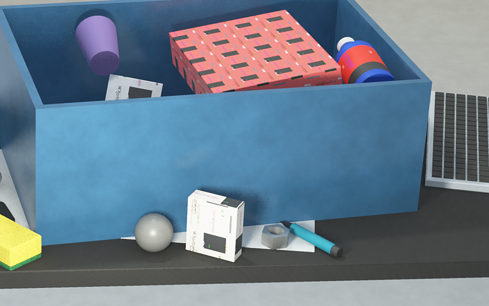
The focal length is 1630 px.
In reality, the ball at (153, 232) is 0.06 m wide.
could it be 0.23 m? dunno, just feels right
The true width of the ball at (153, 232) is 0.06 m.
